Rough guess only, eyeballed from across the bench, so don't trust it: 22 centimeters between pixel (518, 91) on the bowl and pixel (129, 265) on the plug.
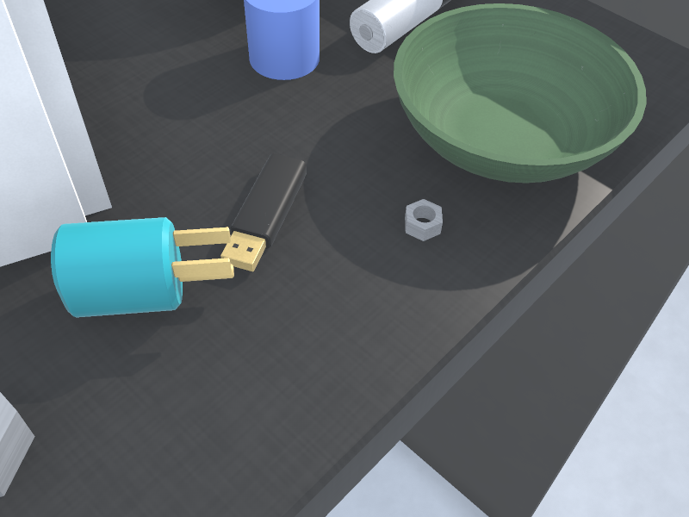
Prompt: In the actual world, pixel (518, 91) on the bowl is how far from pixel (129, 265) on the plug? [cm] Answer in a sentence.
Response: The Euclidean distance from pixel (518, 91) on the bowl to pixel (129, 265) on the plug measures 18.2 centimeters.

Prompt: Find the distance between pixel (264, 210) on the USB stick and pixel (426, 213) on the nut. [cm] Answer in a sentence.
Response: The straight-line distance between pixel (264, 210) on the USB stick and pixel (426, 213) on the nut is 5.9 centimeters.

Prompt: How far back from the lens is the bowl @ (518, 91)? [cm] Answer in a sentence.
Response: Seen from the camera, the bowl @ (518, 91) lies at a depth of 32.1 centimeters.

